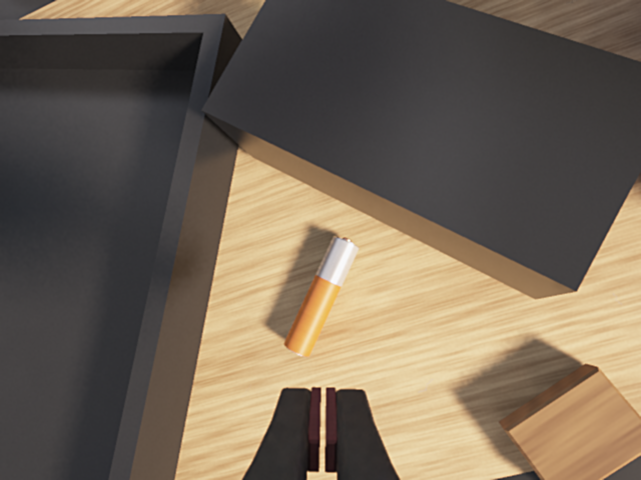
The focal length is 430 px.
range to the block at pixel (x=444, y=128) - 120mm.
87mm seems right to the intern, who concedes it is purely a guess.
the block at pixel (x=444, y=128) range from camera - 120mm.
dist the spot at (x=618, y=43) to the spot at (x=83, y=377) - 243mm.
